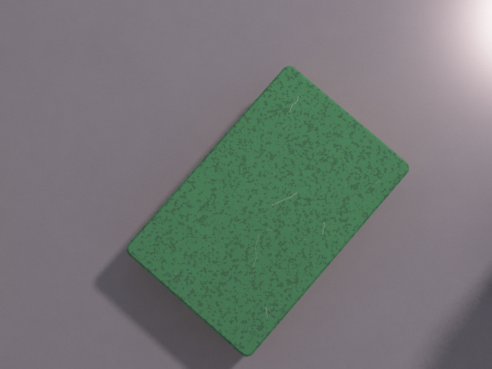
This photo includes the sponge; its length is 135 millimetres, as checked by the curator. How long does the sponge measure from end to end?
135 millimetres
